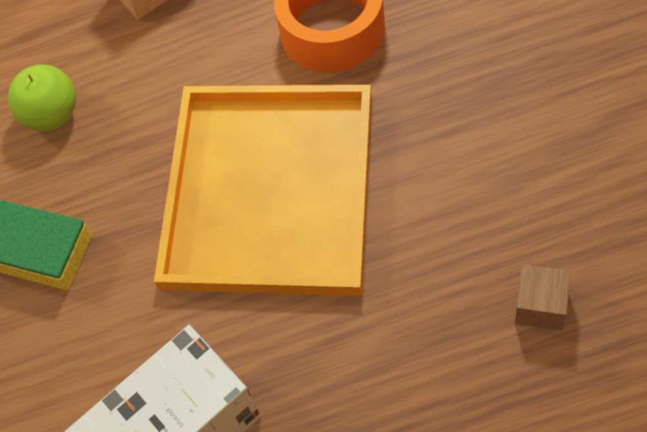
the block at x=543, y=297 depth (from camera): 863 millimeters
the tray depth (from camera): 987 millimeters
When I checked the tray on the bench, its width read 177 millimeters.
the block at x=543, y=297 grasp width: 37 millimeters
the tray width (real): 177 millimeters
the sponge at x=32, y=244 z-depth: 949 millimeters
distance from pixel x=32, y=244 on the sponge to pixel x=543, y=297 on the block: 432 millimeters
